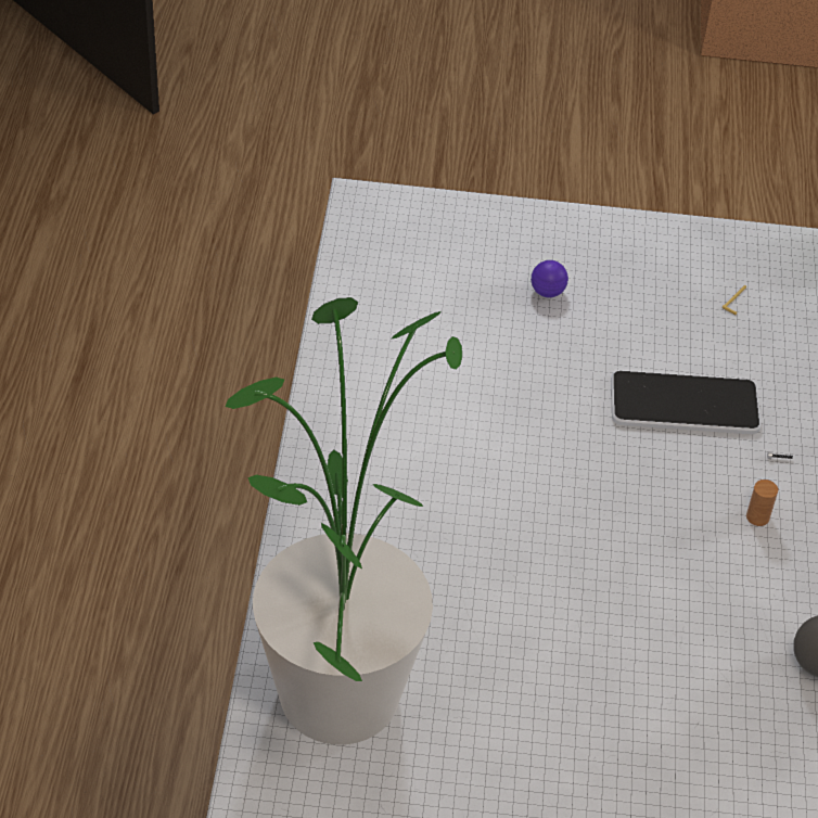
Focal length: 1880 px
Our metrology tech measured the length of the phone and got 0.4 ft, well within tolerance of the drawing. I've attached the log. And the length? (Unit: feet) That's given as 0.4 ft.
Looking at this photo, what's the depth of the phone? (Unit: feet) 5.1 ft from the camera.
